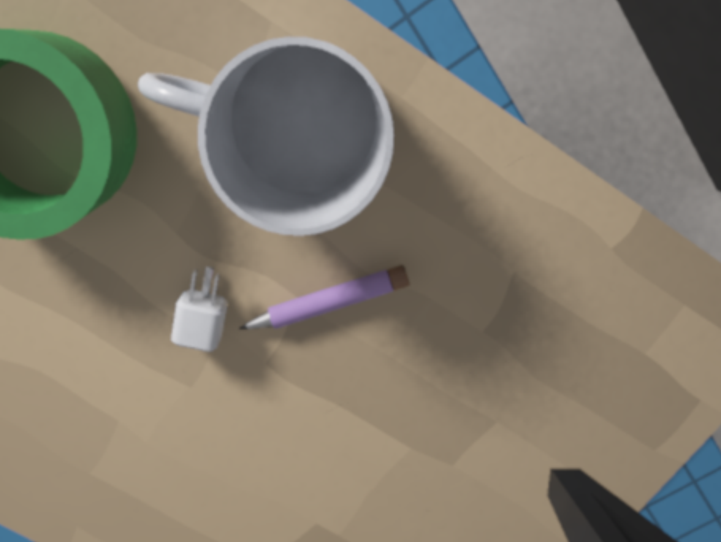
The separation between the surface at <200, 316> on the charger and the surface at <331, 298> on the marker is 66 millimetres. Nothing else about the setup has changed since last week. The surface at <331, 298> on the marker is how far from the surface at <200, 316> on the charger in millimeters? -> 66 millimetres
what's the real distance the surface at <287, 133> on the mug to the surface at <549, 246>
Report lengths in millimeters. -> 143 millimetres
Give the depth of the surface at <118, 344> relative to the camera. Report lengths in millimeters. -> 372 millimetres
